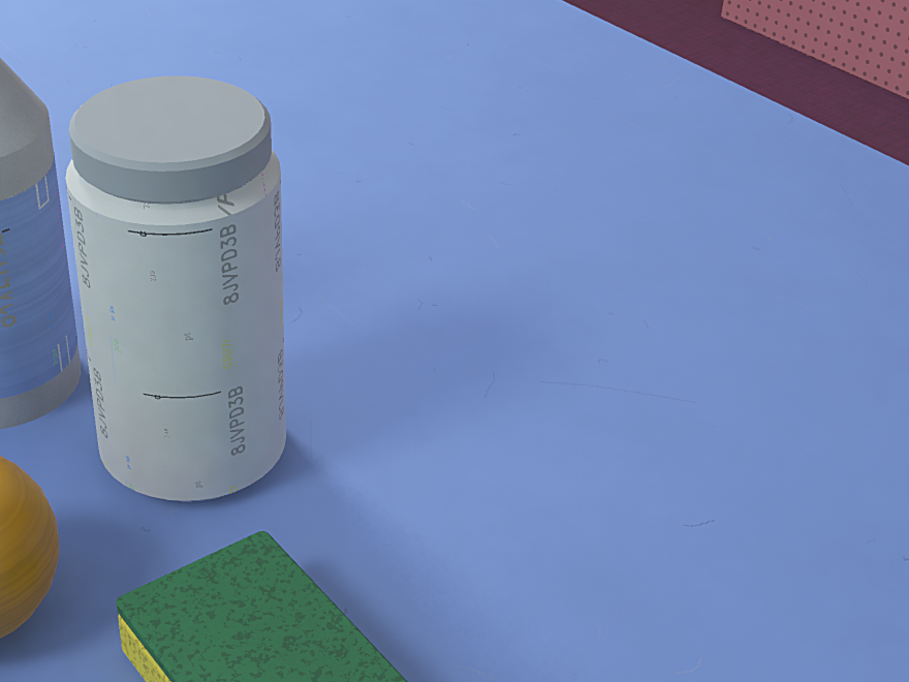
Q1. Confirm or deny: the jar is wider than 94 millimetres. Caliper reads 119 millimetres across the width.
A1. Yes

